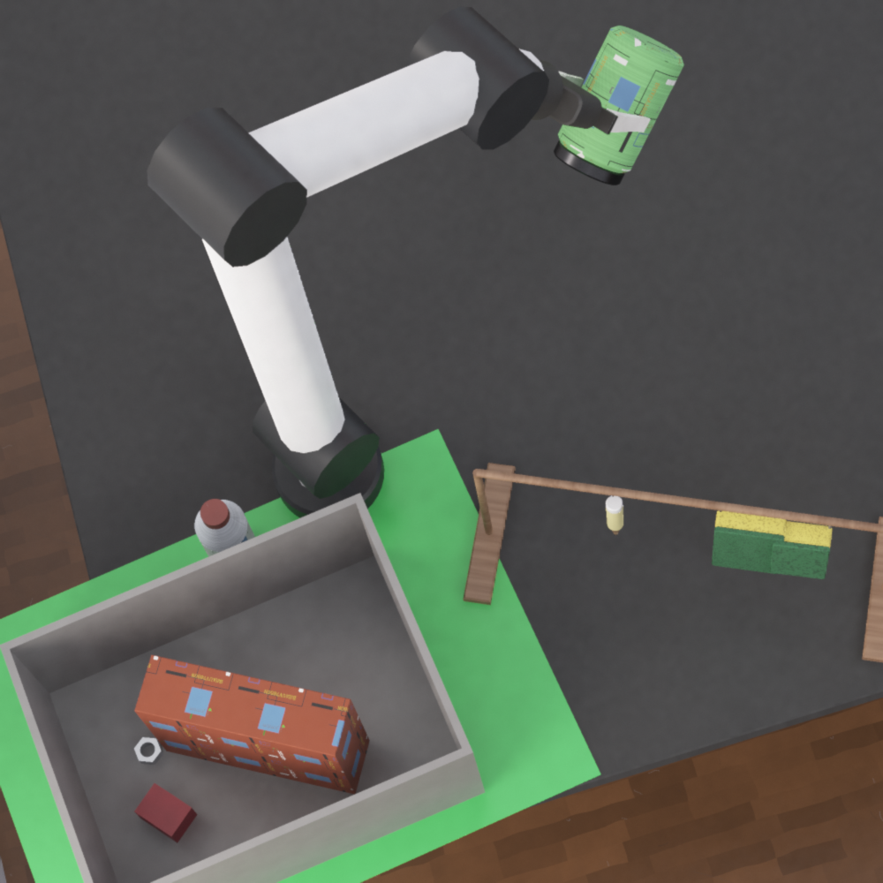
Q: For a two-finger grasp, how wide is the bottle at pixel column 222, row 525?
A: About 0.05 m
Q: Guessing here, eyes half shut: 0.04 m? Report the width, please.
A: About 0.05 m
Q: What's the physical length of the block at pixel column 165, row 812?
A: About 0.05 m
